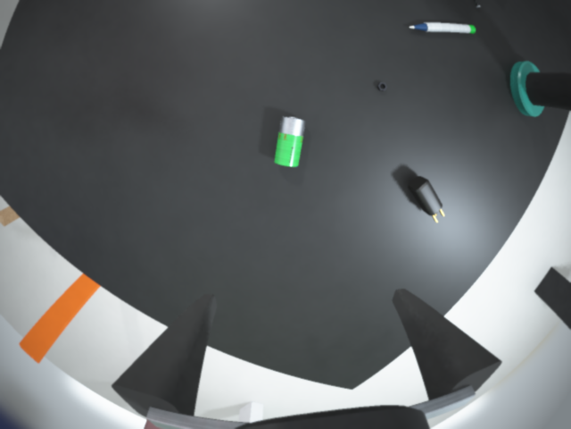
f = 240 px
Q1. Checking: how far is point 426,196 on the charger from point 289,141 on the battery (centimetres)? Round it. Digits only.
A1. 17

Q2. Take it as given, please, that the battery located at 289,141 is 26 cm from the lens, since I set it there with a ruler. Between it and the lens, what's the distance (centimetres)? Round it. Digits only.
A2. 26

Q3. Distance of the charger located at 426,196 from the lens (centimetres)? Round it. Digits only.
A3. 28

